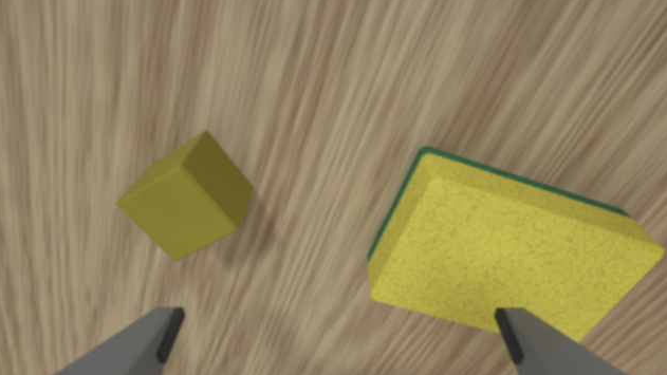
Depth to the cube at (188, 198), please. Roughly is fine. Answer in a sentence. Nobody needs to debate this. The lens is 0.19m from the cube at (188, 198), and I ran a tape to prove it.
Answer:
That's given as 0.19m.
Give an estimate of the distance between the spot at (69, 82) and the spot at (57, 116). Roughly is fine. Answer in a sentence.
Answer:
I get 0.02m.
